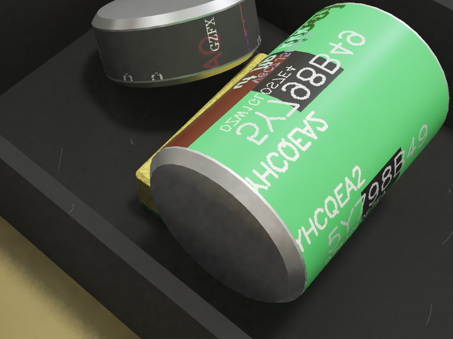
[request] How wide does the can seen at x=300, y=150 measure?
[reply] 7 centimetres
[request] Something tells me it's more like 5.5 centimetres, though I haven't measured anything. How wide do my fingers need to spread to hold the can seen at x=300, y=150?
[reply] 7 centimetres
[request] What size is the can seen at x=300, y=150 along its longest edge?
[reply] 12.6 centimetres
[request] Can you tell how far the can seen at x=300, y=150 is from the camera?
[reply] 23.3 centimetres
